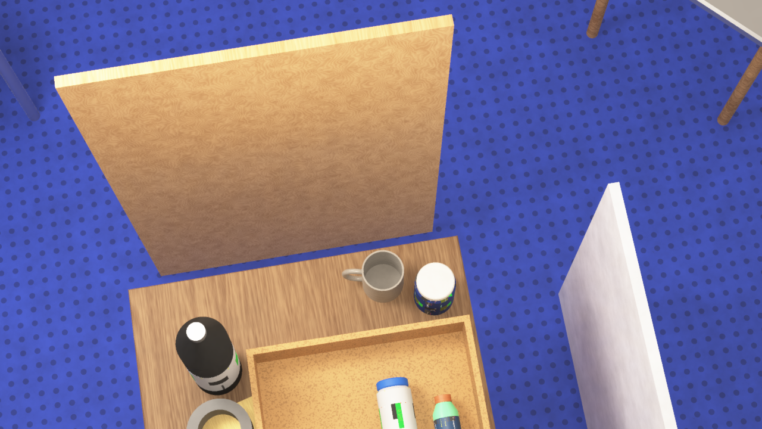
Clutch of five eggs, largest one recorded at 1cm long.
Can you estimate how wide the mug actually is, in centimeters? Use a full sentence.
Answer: In reality, the mug is 9cm wide.
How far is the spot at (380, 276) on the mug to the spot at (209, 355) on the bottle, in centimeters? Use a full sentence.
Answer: Measured in 3D, the distance from the spot at (380, 276) on the mug to the spot at (209, 355) on the bottle is 43cm.
